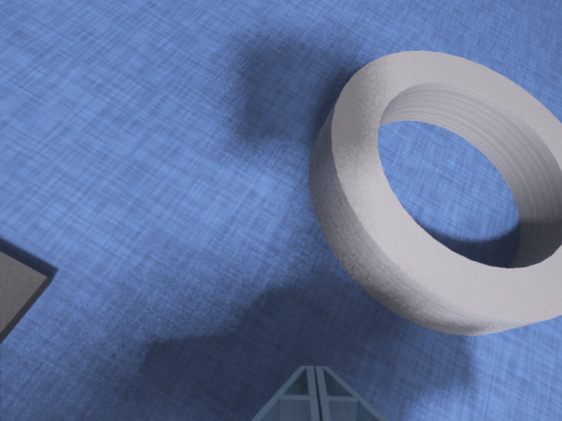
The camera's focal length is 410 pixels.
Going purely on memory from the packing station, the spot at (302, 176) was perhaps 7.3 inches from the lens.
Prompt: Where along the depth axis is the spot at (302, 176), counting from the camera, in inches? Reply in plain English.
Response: The spot at (302, 176) has a depth from the camera of 6 inches.

